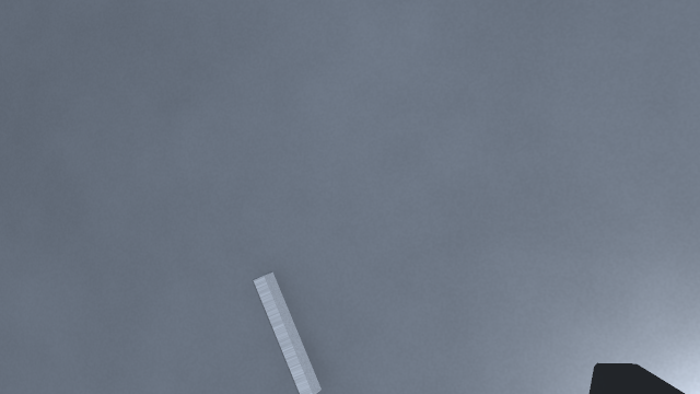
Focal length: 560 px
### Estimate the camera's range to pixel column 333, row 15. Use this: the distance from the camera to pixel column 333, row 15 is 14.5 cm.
14.5 cm

